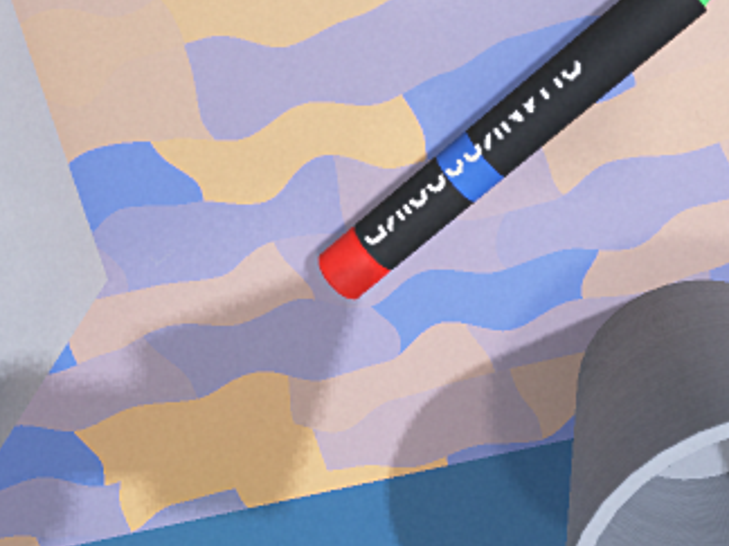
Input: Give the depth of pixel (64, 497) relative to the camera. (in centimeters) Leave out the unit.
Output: 29.4
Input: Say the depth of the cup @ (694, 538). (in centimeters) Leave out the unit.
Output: 26.1
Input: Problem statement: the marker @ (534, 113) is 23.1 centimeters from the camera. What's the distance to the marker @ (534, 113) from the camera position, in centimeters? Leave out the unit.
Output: 23.1
